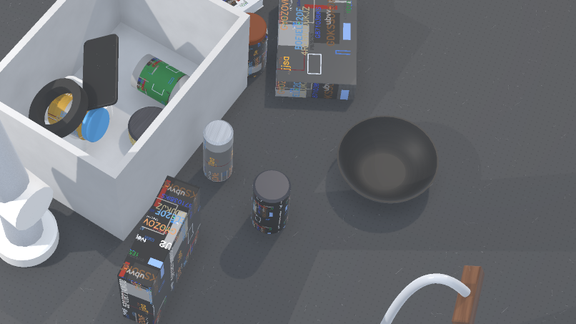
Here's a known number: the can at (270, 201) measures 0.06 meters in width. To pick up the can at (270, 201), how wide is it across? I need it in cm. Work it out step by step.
Actual span ≈ 6.0 cm (from the question)
No estimate is needed, so the answer is 6.0 cm.
